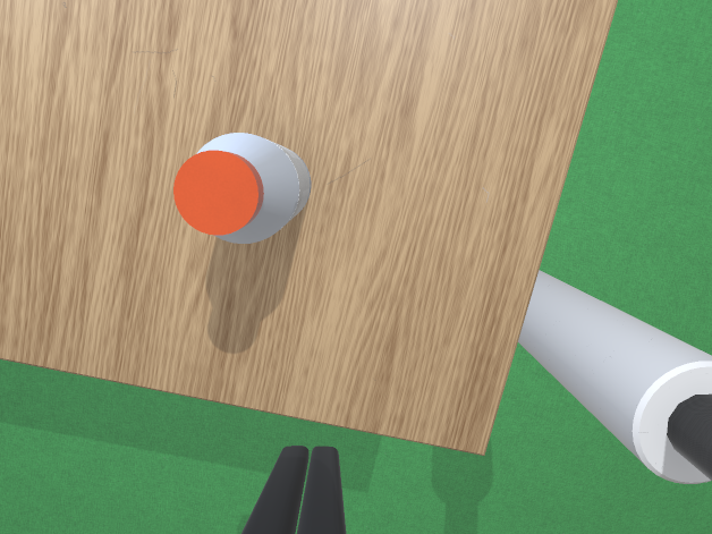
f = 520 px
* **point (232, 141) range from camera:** 216 millimetres
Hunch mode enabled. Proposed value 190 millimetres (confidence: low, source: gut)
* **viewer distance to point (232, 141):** 216 millimetres
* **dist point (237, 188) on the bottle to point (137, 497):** 1210 millimetres
